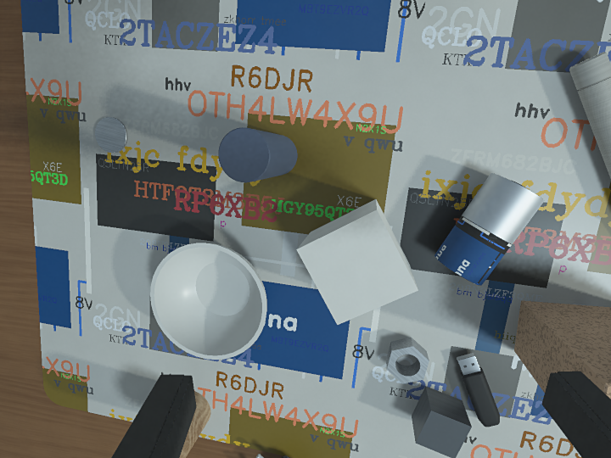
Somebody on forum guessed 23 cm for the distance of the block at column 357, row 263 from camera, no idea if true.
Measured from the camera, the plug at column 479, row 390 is 25.7 cm away.
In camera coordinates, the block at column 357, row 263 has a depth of 21.2 cm.
